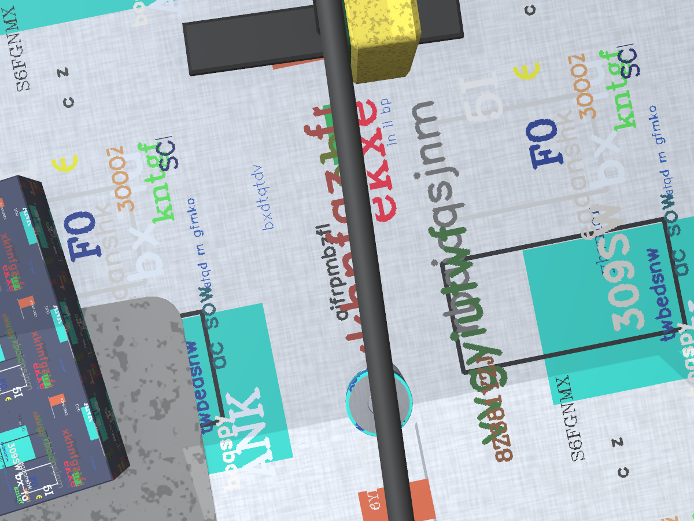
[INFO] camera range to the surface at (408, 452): 91.6 centimeters
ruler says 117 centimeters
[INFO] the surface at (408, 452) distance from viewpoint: 117 centimeters
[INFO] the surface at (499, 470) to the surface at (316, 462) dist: 13.6 centimeters
